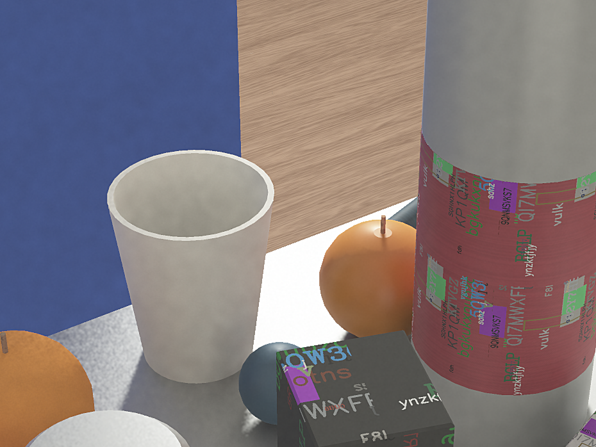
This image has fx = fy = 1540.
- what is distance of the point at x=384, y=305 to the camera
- 30.2 inches
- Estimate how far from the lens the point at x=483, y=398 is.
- 27.9 inches
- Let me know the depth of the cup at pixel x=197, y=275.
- 28.6 inches
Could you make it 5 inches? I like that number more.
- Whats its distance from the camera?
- 28.6 inches
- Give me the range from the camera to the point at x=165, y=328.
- 29.7 inches
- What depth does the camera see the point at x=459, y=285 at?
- 26.8 inches
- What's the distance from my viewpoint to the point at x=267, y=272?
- 33.6 inches
